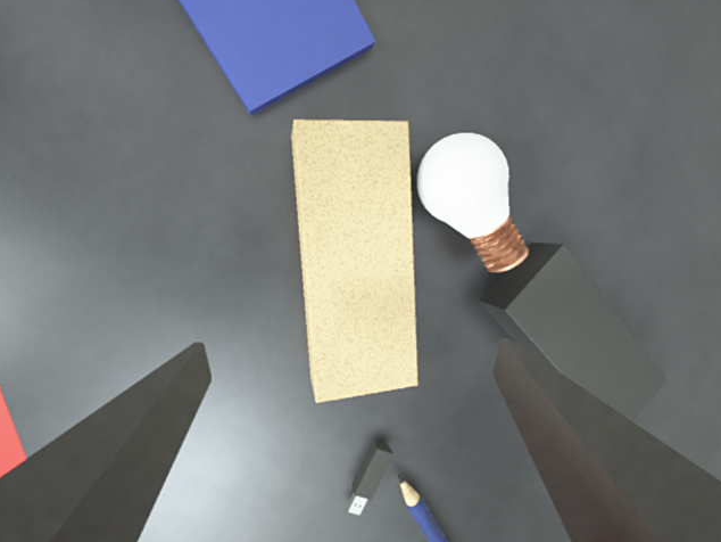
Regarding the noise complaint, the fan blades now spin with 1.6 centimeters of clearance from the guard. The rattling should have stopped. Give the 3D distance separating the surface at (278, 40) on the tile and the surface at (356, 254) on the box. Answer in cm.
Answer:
about 11.7 centimeters
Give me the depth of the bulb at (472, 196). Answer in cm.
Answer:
about 16.7 centimeters
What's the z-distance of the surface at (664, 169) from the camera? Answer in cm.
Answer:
about 25 centimeters
